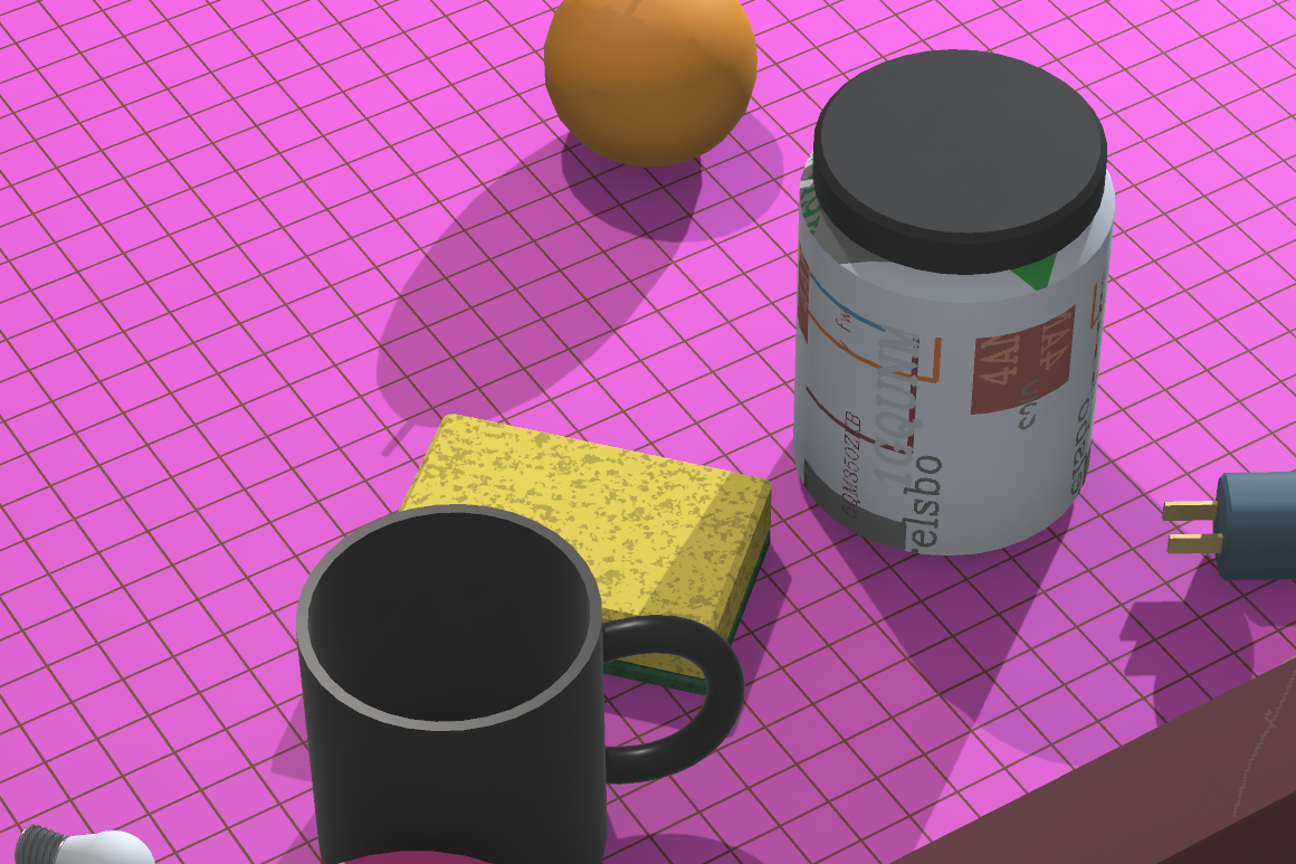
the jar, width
~84 millimetres
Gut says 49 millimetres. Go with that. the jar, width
~84 millimetres
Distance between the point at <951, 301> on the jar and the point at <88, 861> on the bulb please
~268 millimetres
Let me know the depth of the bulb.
~1020 millimetres
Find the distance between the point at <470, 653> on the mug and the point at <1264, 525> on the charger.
~223 millimetres
